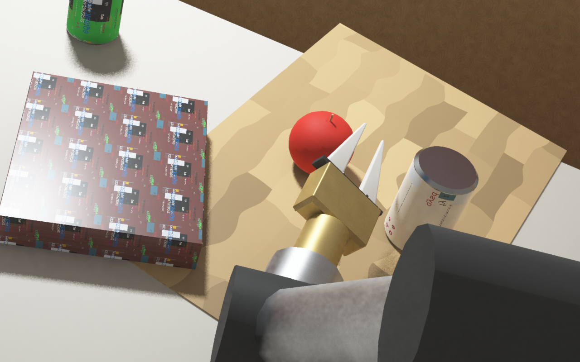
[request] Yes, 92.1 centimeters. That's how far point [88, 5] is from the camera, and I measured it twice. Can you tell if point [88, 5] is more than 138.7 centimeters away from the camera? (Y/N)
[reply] N
